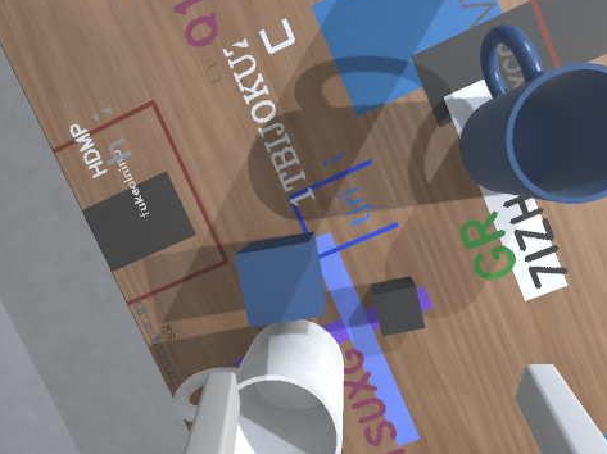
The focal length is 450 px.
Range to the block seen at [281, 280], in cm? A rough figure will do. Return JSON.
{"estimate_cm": 30}
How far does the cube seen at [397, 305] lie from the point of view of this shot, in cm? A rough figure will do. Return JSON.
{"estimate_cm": 31}
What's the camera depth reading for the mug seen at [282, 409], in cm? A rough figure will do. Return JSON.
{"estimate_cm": 36}
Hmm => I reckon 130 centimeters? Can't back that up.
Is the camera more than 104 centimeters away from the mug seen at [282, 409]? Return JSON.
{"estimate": false}
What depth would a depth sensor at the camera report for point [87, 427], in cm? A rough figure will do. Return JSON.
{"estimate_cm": 136}
